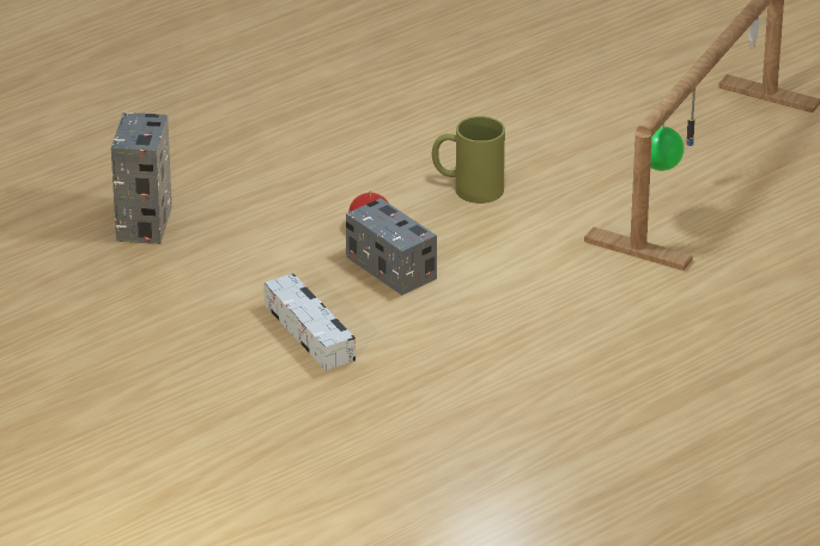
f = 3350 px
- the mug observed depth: 4.96 m
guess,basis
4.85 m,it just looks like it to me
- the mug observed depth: 4.96 m
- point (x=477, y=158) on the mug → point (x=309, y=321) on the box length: 0.44 m
